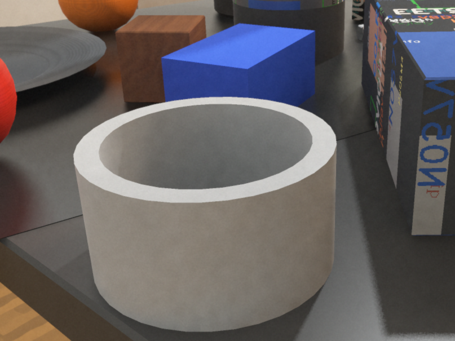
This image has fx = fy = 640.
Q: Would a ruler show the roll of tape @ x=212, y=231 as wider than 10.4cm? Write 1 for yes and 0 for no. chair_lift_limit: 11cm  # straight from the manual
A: 0
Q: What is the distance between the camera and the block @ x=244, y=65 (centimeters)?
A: 33.4
